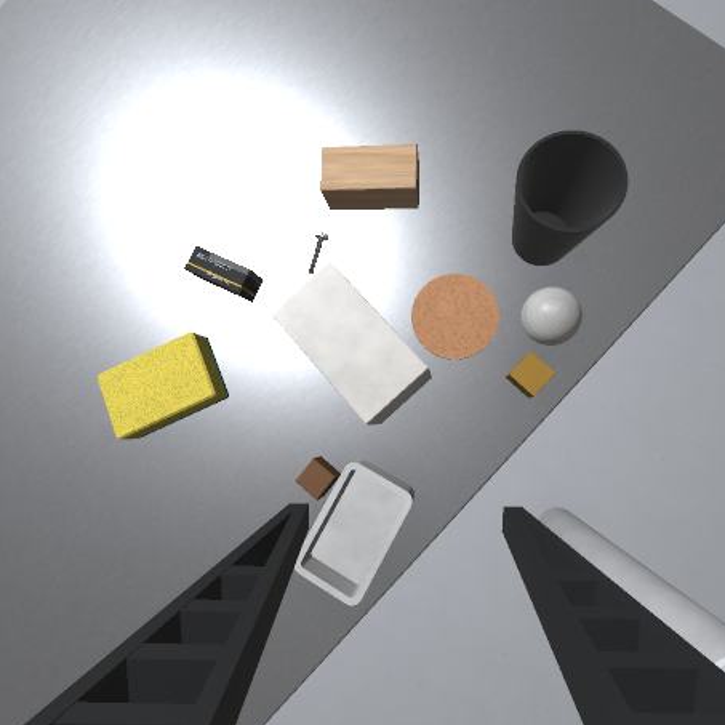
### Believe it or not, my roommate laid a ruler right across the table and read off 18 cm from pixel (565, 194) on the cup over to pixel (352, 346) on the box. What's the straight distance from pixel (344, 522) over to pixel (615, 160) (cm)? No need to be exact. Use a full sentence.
Going straight from pixel (344, 522) to pixel (615, 160) covers 29 cm.

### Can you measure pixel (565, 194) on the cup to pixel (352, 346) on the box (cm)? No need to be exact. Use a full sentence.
Measured point to point, pixel (565, 194) on the cup and pixel (352, 346) on the box are 18 cm apart.

